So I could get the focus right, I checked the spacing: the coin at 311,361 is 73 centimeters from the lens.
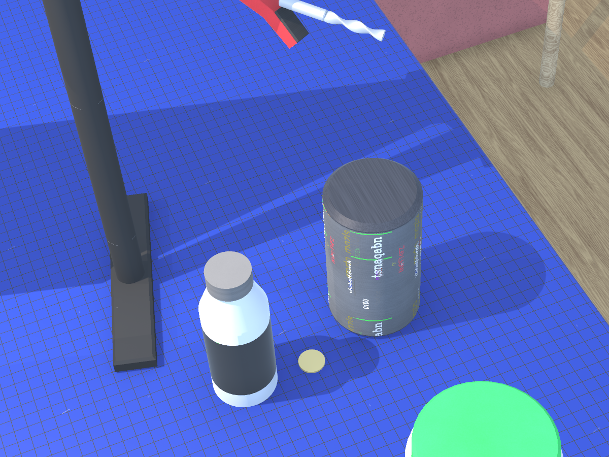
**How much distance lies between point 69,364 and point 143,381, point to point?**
Measured in 3D, the distance from point 69,364 to point 143,381 is 4.8 centimeters.

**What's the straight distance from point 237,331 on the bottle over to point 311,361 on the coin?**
The 3D distance between point 237,331 on the bottle and point 311,361 on the coin comes to 8.5 centimeters.

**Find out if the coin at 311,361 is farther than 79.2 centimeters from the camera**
nope

